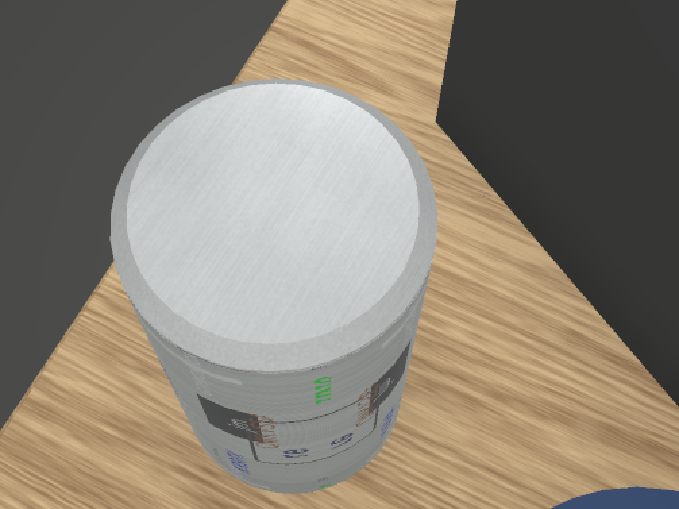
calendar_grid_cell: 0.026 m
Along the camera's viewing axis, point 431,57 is 0.357 m out.
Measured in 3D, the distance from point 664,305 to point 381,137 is 0.12 m.
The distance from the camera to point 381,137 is 0.2 m.
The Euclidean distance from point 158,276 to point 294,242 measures 0.027 m.
